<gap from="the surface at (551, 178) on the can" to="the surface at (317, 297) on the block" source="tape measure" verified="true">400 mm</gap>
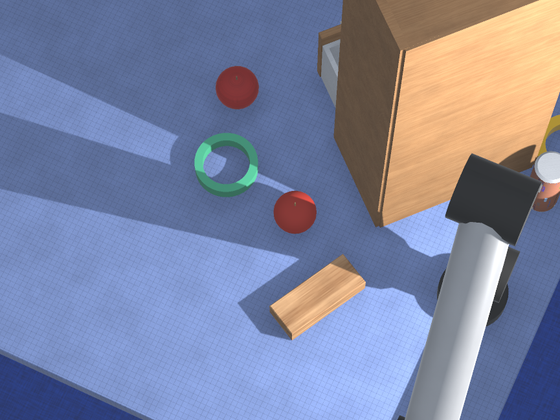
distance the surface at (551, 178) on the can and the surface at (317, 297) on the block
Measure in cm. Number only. 40
